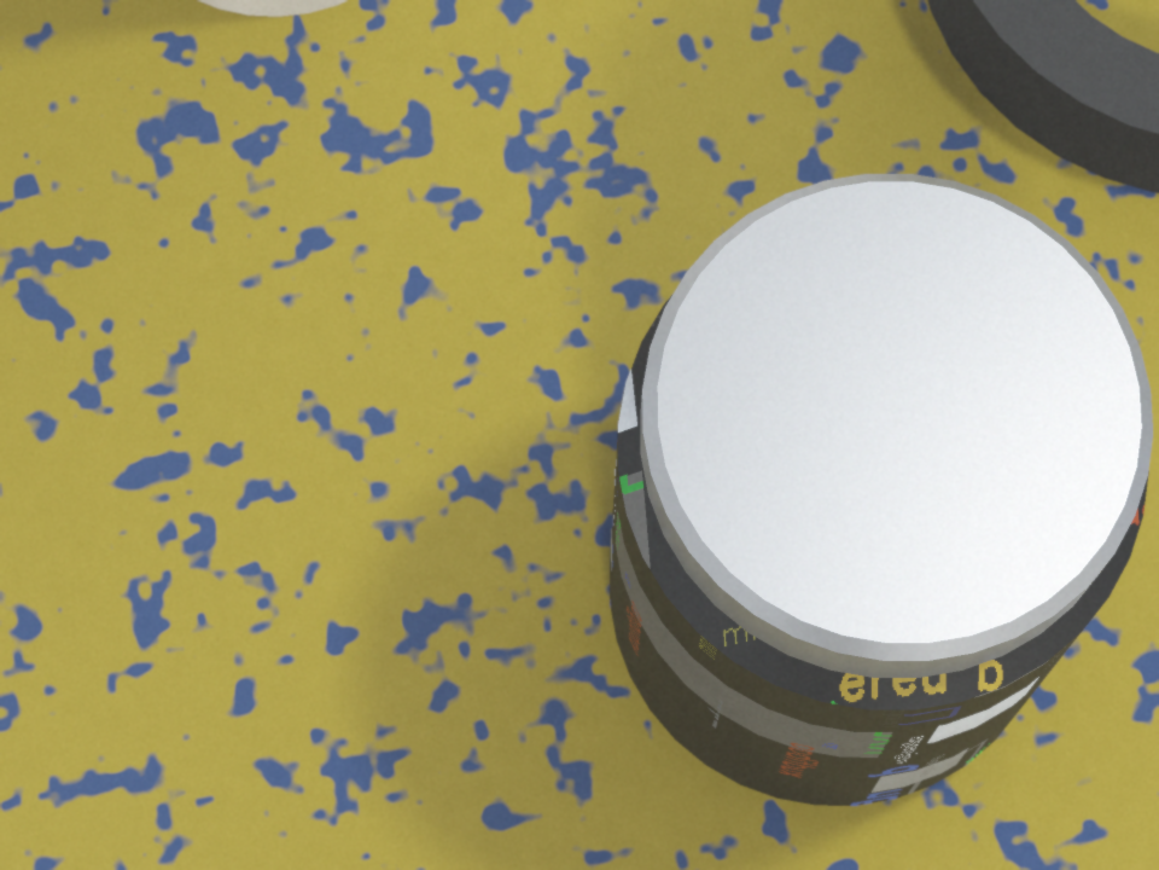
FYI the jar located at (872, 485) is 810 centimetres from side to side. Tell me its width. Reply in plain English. 810 centimetres can't be right. It looks like about 7.4 centimetres.
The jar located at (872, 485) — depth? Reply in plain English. It's about 37.5 centimetres away.
